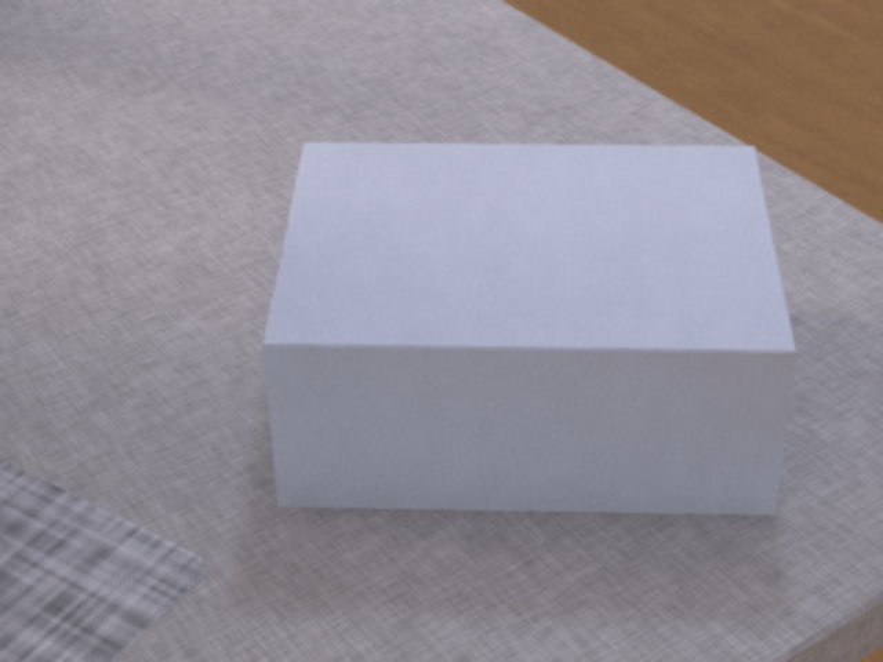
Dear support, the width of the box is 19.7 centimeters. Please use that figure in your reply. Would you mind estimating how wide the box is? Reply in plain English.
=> The answer is 19.7 centimeters.
